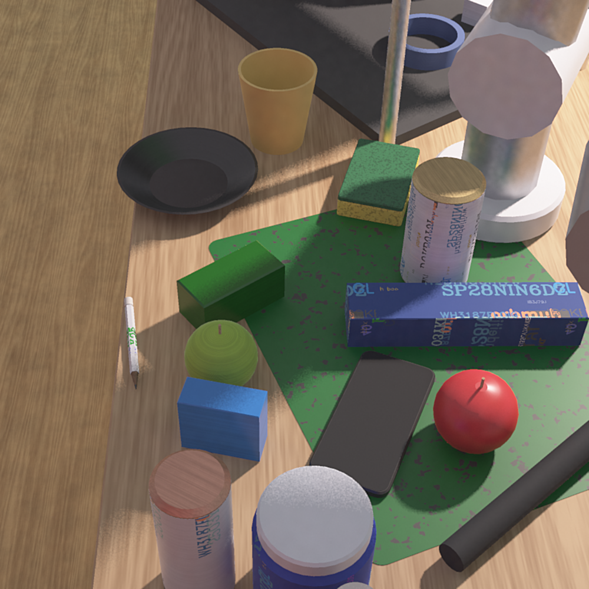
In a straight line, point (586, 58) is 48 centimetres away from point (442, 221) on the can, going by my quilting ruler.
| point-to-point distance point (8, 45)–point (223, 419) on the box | 215 centimetres |
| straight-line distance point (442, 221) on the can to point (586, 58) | 48 centimetres |
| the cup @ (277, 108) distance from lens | 104.9 centimetres |
